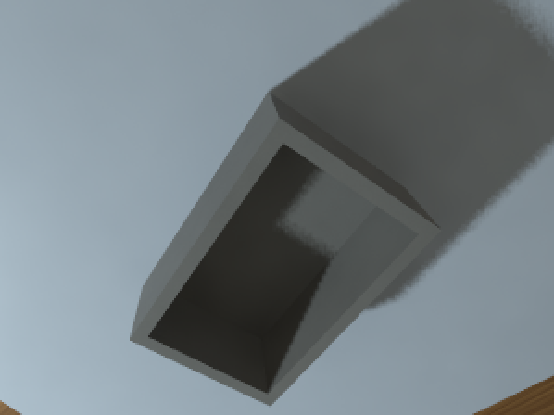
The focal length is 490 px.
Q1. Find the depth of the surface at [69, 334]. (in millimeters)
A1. 273

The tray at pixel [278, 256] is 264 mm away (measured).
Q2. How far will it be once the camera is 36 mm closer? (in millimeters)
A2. 228

